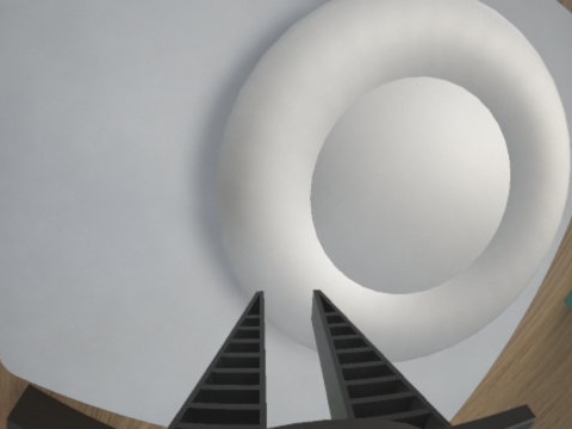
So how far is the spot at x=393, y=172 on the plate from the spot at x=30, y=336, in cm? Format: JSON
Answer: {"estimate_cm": 28.8}
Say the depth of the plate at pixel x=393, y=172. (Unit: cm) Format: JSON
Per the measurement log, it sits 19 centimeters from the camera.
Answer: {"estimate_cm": 19}
